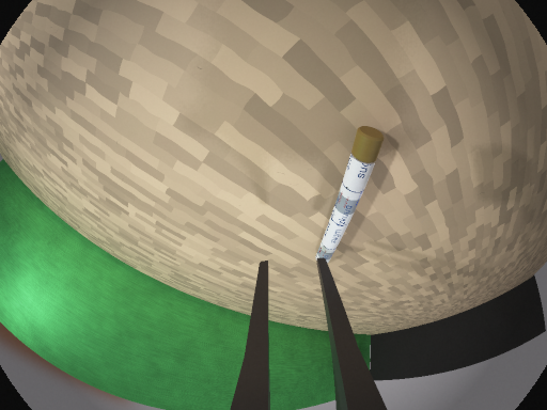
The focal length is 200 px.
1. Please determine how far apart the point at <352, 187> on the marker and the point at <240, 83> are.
7.8 cm.
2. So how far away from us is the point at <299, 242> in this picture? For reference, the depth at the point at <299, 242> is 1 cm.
I think there's been a mix-up: it looks like 17.6 cm, not 1 cm.
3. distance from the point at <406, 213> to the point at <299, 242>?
9.6 cm.
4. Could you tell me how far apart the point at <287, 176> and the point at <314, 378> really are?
87.9 cm.
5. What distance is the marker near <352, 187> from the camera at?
10.1 cm.
